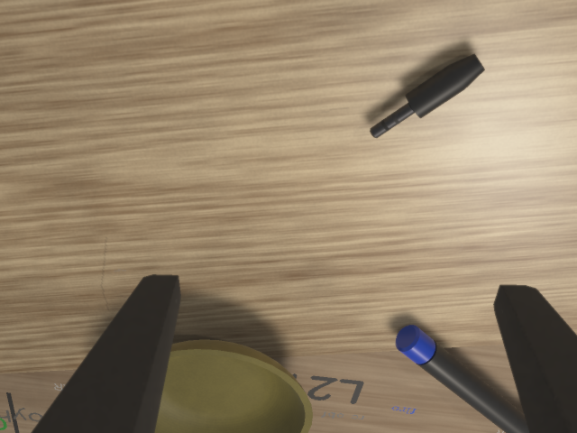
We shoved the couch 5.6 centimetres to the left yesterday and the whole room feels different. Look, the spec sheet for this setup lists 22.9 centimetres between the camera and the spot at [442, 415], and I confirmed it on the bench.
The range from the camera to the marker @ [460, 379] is 19.8 centimetres.
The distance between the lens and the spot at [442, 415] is 22.9 centimetres.
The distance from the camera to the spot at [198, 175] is 15.9 centimetres.
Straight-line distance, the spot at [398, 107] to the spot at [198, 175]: 5.5 centimetres.
